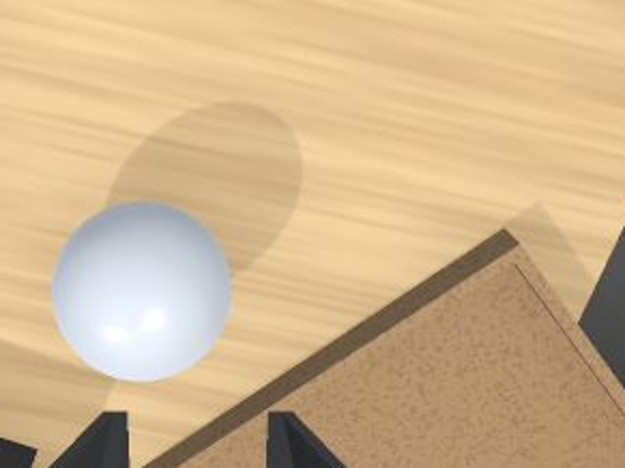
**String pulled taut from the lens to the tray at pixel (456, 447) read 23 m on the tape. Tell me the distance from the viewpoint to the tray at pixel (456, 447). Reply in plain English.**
That 23 m doesn't fit this picture. I'd estimate 22.7 cm.

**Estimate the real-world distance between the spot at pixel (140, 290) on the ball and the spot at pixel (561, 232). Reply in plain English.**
I'd say 11.3 cm.

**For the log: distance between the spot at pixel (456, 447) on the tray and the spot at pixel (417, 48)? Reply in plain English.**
They're about 11.5 cm apart.

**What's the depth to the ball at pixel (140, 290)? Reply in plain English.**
Roughly 15.5 cm.

